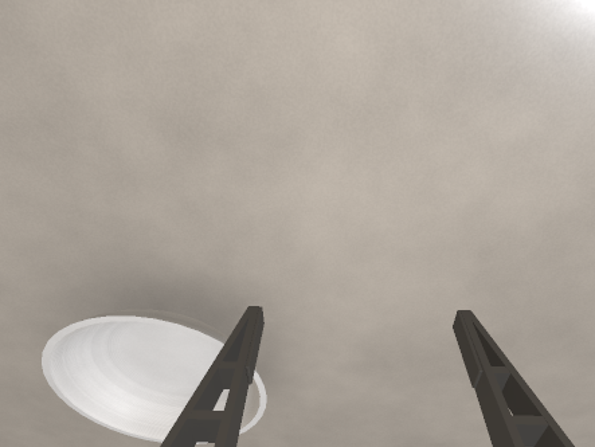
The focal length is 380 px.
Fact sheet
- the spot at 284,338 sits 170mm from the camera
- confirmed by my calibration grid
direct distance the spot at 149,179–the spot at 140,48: 40mm
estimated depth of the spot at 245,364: 96mm
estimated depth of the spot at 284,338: 170mm
